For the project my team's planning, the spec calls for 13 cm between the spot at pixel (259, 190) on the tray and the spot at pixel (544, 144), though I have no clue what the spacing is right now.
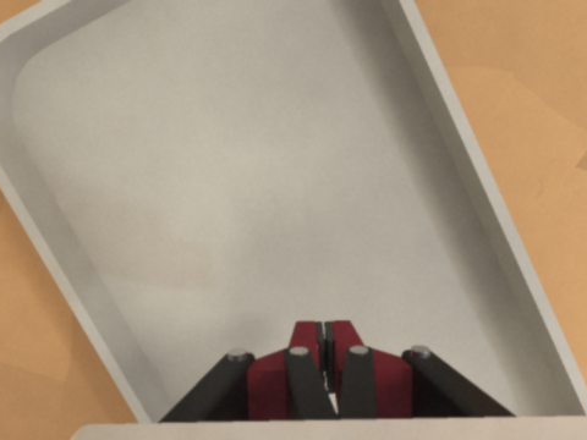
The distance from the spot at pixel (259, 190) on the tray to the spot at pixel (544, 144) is 11.1 cm.
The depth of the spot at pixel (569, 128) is 18.1 cm.
